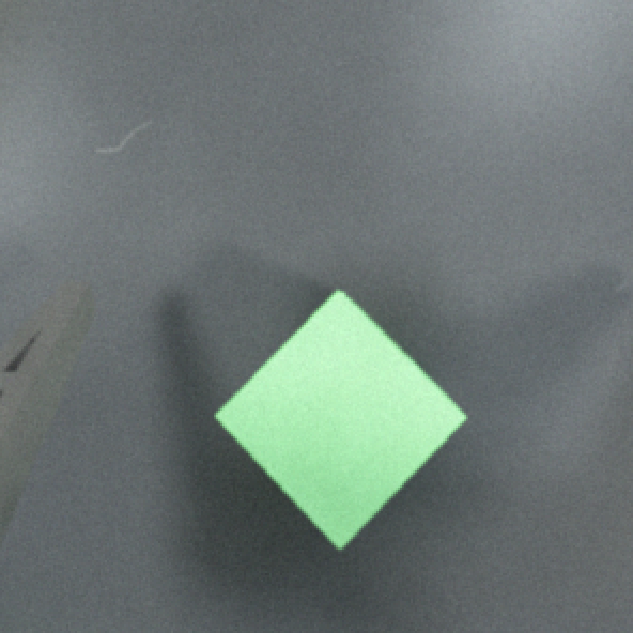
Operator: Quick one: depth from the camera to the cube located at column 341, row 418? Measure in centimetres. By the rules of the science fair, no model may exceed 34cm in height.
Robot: 10.4cm.
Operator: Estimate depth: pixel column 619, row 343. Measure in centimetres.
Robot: 12.6cm.
